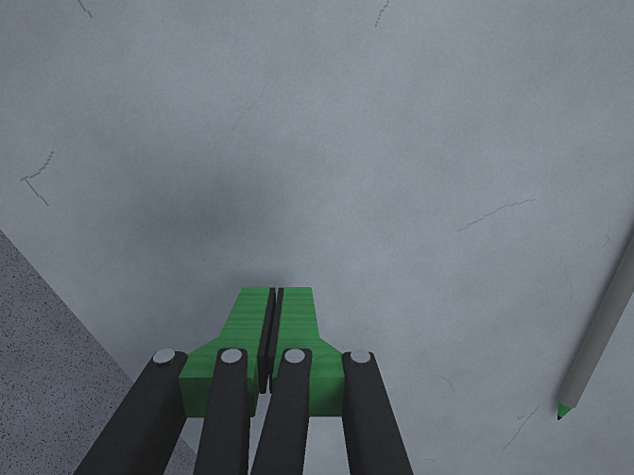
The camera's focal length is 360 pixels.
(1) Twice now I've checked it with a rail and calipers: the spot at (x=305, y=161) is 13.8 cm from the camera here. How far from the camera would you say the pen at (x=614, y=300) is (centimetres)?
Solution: 15.2 cm
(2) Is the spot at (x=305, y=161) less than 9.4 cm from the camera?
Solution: No
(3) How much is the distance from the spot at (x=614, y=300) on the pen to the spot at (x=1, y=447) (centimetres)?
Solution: 55.7 cm
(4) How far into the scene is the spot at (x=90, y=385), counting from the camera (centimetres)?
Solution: 50.7 cm
